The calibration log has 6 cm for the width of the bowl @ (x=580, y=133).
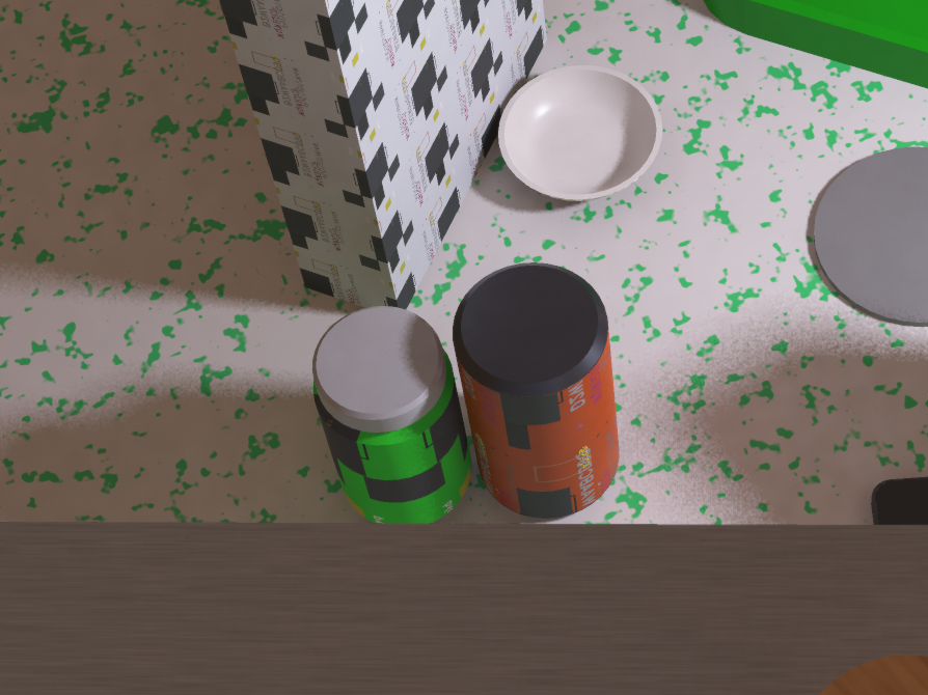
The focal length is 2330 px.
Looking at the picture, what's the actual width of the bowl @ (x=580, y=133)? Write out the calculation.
Physical size = 6.0 cm (as stated)
There's nothing to calculate: the width is 6.0 cm.
